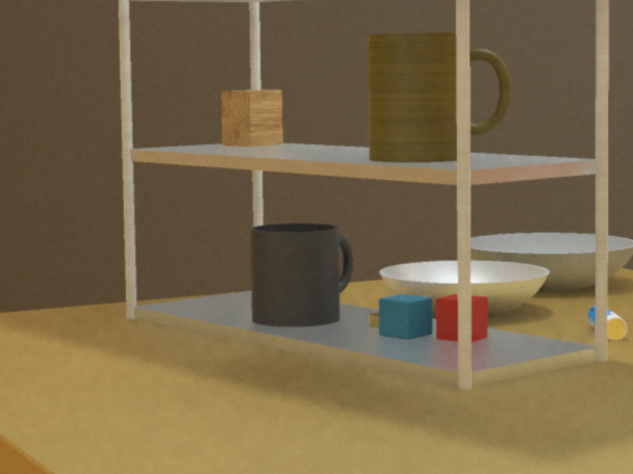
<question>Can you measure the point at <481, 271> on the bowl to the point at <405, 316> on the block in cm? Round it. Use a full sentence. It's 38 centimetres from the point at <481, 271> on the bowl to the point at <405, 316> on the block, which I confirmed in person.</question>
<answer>In the real scene, the point at <481, 271> on the bowl and the point at <405, 316> on the block are separated by 38 centimetres, point to point.</answer>
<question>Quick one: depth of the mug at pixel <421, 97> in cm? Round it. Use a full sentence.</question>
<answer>The z-distance from the camera to the mug at pixel <421, 97> is 167 centimetres.</answer>
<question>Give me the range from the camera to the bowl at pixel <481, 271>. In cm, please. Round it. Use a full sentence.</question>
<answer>The bowl at pixel <481, 271> sits 212 centimetres from the camera.</answer>
